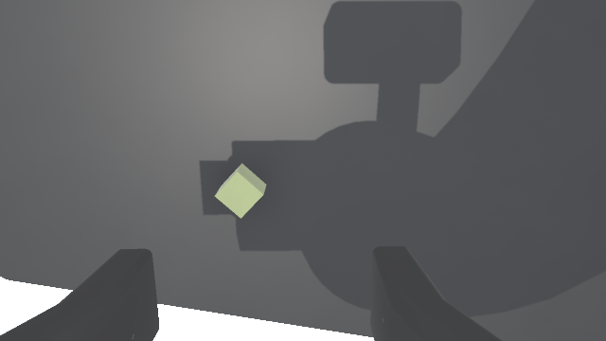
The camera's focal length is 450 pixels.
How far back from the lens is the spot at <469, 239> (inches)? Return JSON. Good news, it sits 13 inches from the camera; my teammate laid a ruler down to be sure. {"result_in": 13}
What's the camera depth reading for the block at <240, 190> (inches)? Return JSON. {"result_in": 11.7}
